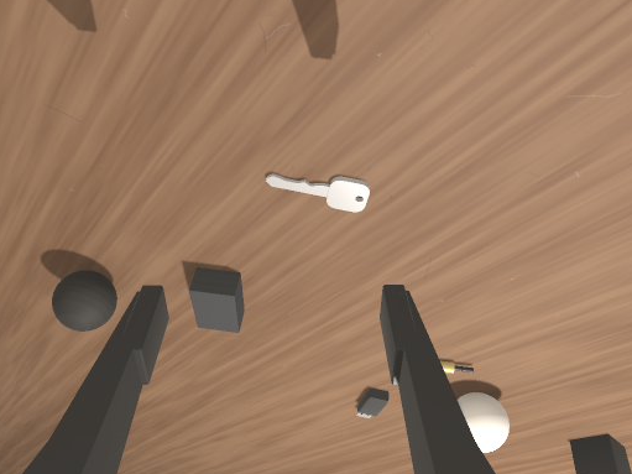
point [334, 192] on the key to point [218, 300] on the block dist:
0.11 m
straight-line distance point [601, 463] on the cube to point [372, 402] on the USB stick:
0.19 m
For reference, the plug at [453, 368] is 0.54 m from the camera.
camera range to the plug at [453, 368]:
0.54 m
